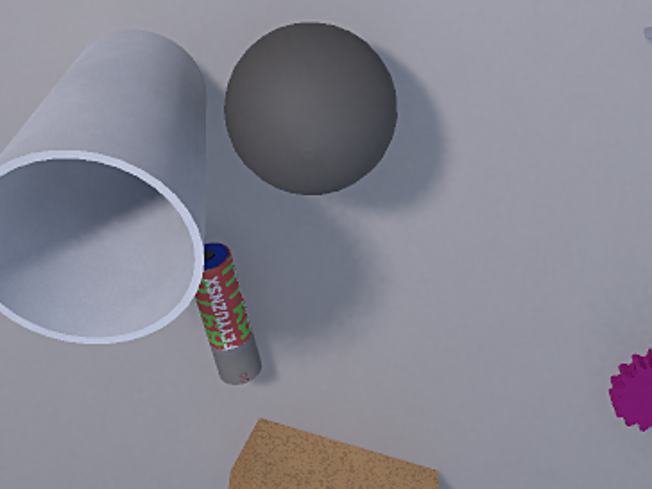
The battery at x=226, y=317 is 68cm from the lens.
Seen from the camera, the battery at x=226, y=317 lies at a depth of 68cm.
